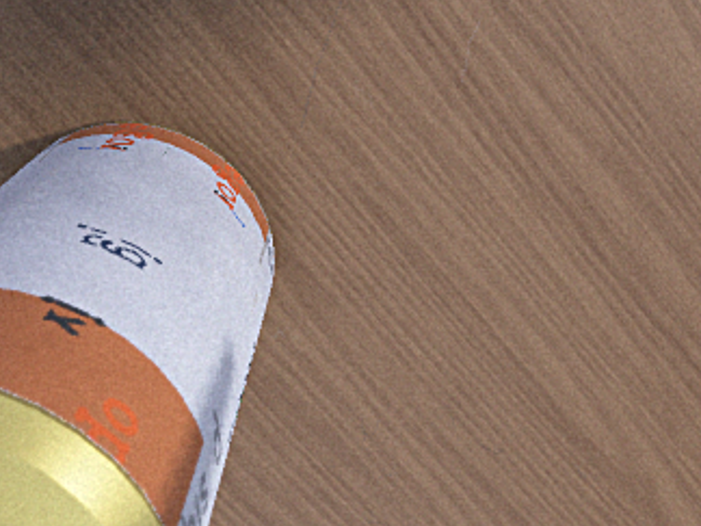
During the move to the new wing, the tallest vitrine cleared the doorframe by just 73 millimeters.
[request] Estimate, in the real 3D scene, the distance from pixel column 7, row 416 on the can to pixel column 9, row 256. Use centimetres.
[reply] About 3.9 centimeters
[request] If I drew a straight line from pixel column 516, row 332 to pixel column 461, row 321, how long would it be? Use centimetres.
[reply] About 1.4 centimeters
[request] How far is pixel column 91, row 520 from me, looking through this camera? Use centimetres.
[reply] About 11.7 centimeters
